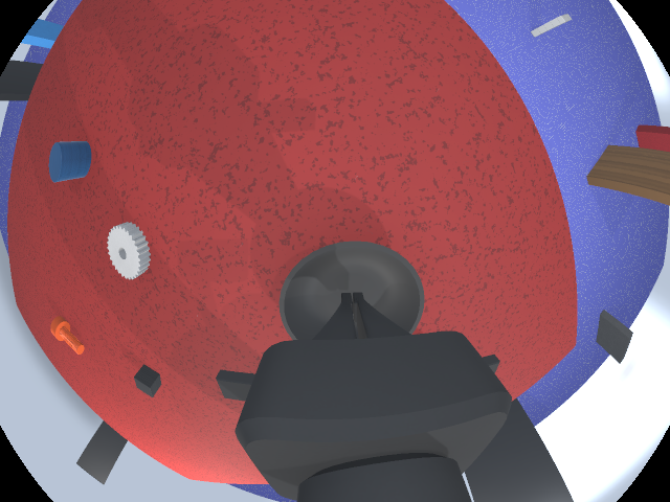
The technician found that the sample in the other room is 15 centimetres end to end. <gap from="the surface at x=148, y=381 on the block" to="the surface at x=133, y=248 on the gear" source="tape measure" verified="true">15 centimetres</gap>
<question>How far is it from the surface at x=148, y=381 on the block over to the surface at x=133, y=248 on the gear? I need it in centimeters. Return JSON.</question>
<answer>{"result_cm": 15}</answer>
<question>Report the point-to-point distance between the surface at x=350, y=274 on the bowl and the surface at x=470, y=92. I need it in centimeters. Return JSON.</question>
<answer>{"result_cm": 13}</answer>
